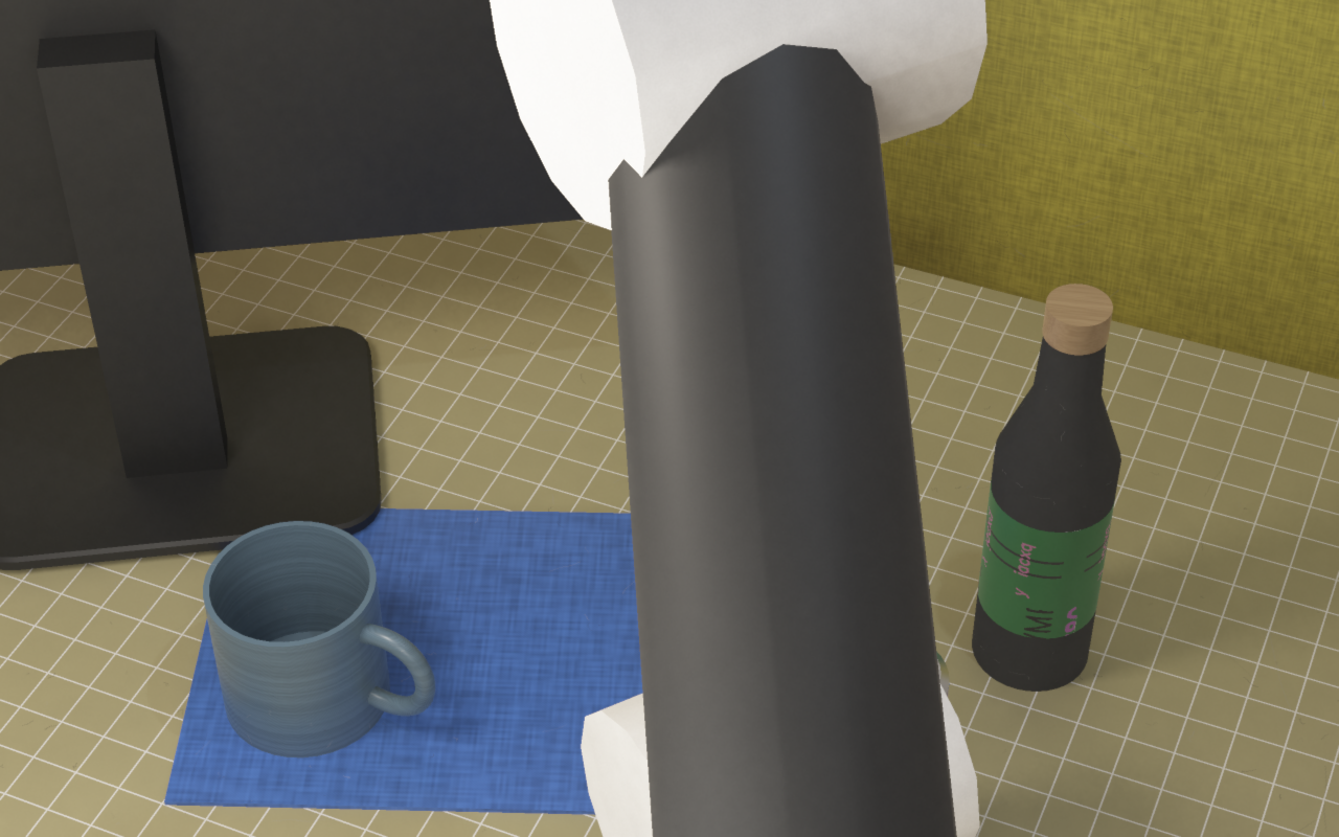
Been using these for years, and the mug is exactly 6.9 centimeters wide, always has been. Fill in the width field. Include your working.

Physical size ≈ 6.9 cm, as given
There's nothing to calculate: the width is 6.9 cm.
